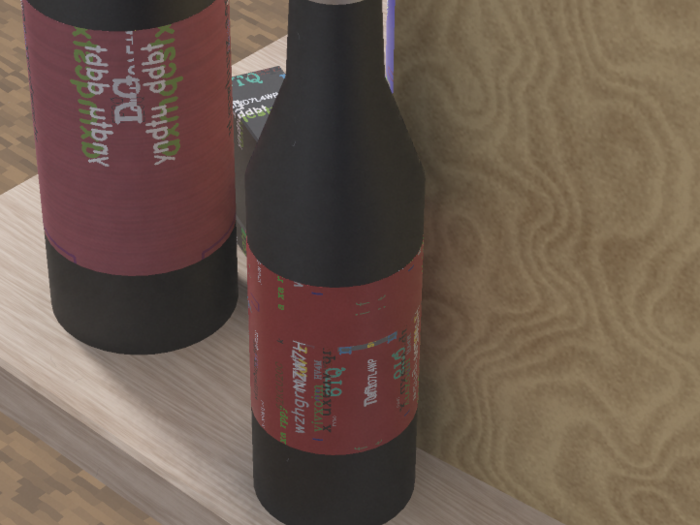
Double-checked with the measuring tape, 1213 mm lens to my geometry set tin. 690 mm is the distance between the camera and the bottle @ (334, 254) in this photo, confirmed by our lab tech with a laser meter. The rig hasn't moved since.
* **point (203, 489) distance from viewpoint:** 783 mm.
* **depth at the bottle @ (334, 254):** 690 mm.
